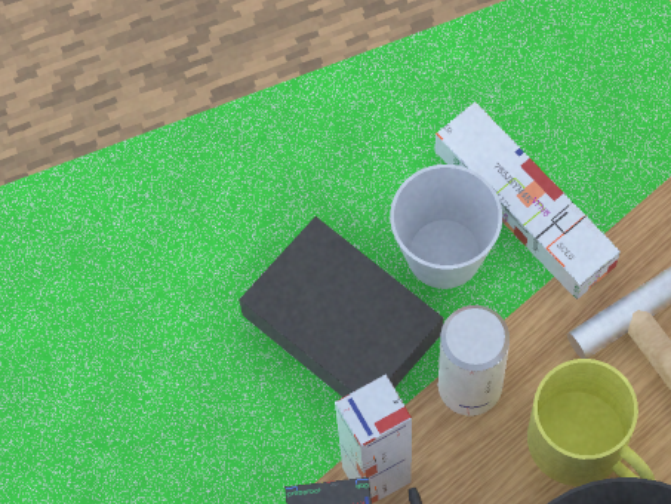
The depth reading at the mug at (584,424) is 1.67 meters.
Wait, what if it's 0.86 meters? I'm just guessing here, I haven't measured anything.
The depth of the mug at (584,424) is 1.67 meters.
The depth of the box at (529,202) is 1.7 meters.
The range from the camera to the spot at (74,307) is 1.72 meters.
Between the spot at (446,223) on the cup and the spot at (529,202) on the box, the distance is 0.08 meters.
